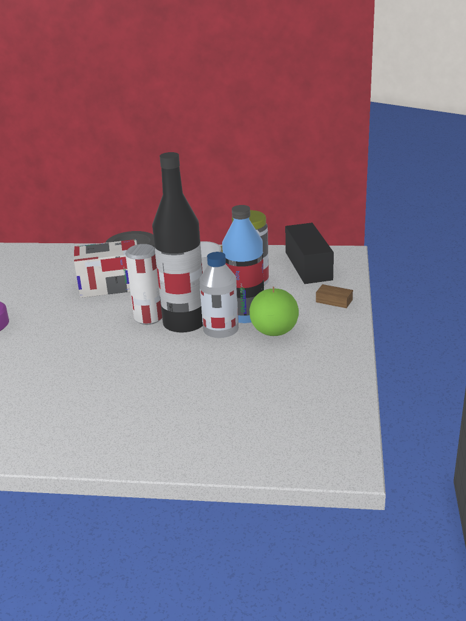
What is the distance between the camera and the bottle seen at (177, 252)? 1.24 m
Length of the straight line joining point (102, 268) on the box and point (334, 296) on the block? 0.42 m
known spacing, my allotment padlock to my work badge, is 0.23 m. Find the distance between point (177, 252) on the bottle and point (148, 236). 0.32 m
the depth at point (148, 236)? 1.55 m
